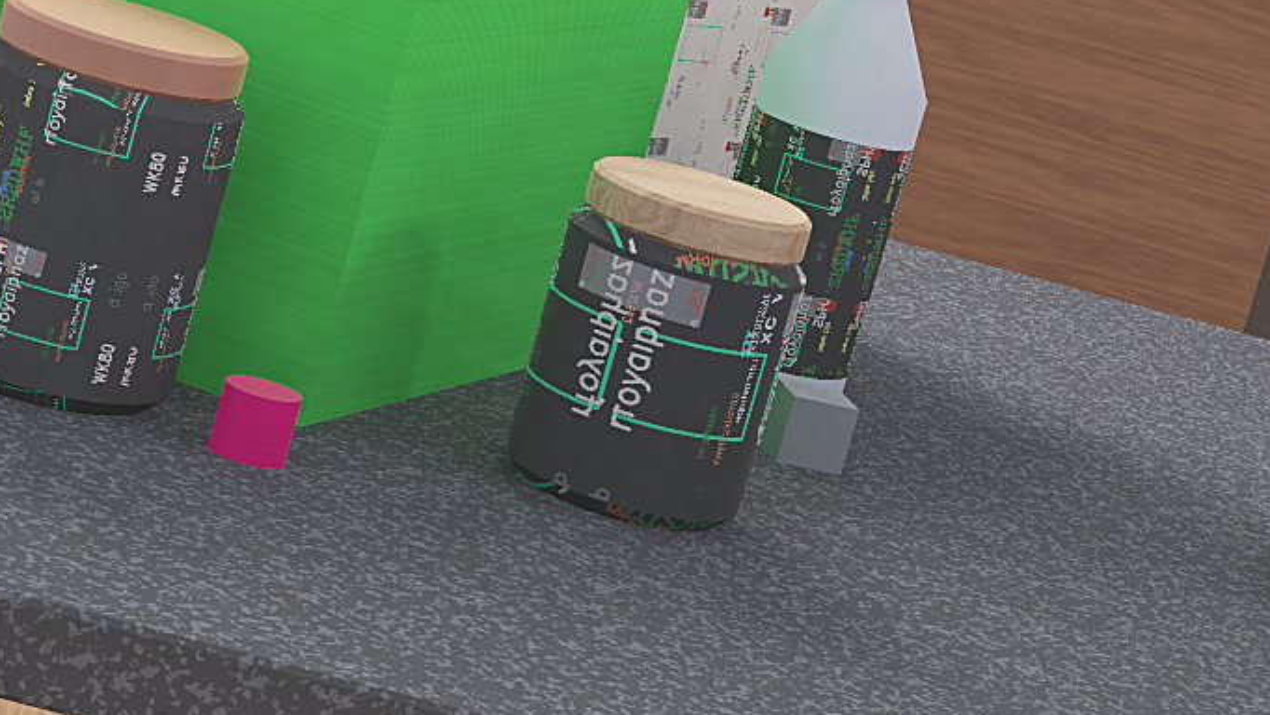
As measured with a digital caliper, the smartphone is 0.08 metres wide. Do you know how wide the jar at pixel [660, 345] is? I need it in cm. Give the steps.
Depth: about 162.3 cm
Edges: (543, 312), (778, 379)
Size in the image = sqrt((778 - 543)^2 + (379 - 312)^2) = 244 px
Focal length: about 4960 px
True size = depth * size in the image / focal length = 162.3 * 244 / 4960 = 8.0 cm
